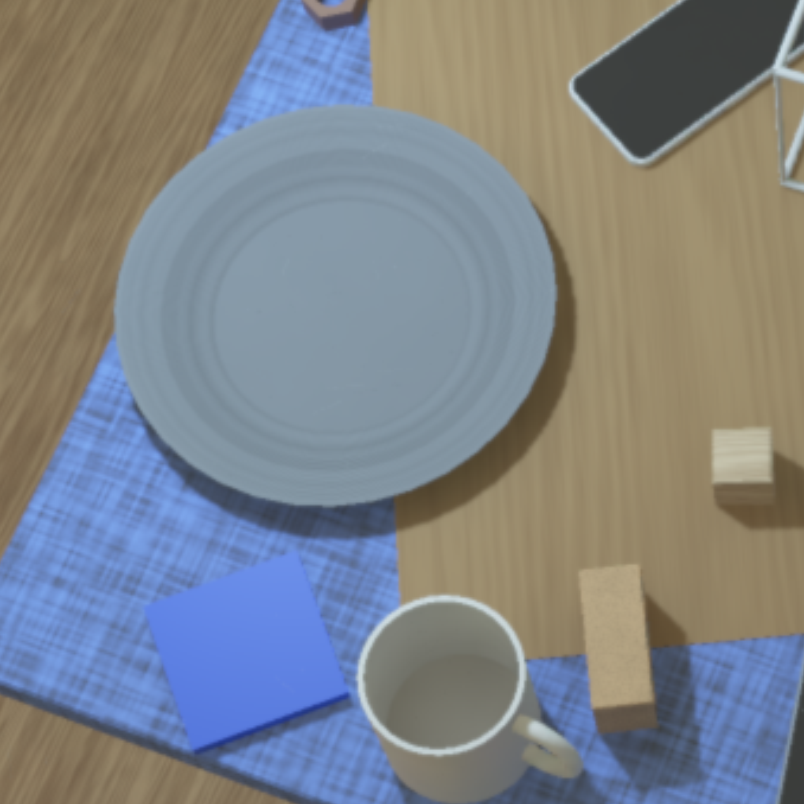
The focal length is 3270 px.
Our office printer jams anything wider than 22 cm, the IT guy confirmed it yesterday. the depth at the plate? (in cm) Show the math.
True span ~ 24.8 cm
Endpoints: (115, 304), (553, 304)
Span in pixels = 553 - 115 = 438 px
Depth = focal length * true span / span in pixels = 3270 * 24.8 / 438 = 185.2 cm
